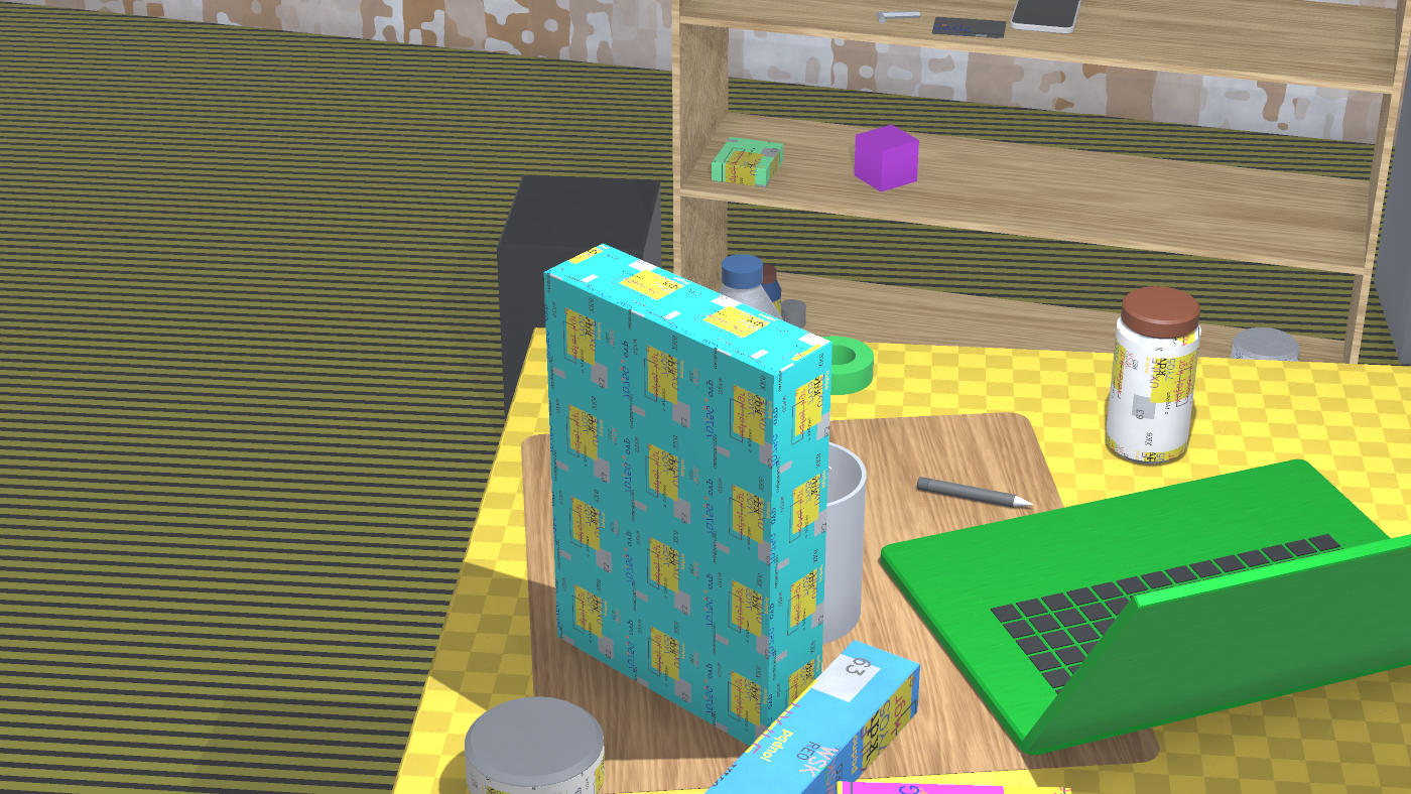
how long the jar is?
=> 0.13 meters.
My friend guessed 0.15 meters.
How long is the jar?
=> 0.13 meters.
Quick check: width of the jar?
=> 0.06 meters.
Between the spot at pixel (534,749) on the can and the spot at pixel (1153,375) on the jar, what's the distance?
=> 0.57 meters.
